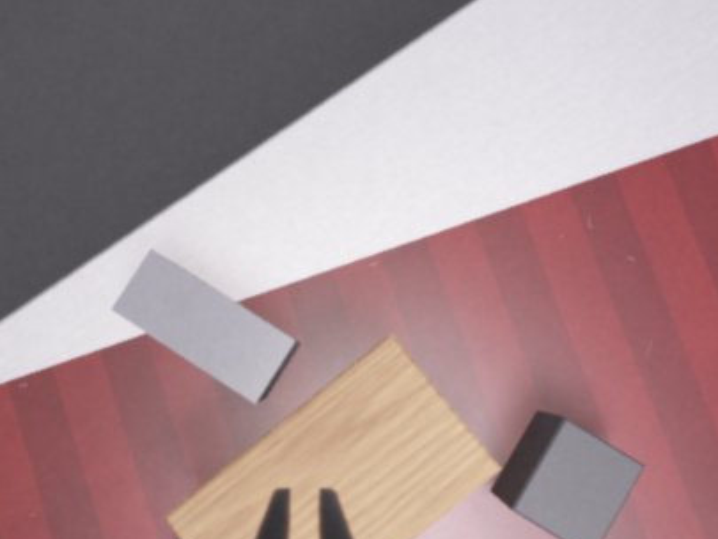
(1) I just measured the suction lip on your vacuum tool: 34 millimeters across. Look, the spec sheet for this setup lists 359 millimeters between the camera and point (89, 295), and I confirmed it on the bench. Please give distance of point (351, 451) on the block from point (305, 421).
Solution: About 22 millimeters
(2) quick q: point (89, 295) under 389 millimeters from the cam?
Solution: Yes
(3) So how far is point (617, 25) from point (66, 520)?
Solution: About 365 millimeters
